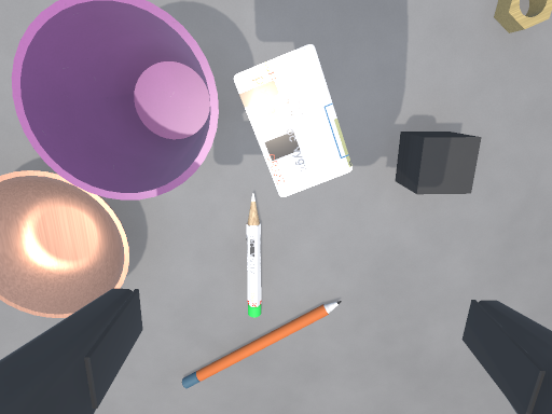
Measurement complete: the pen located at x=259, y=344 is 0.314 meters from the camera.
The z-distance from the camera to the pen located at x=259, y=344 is 0.314 meters.
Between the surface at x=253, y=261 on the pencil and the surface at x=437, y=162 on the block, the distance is 0.158 meters.
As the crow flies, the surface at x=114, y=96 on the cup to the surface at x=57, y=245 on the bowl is 0.138 meters.
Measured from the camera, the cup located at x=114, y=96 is 0.223 meters away.
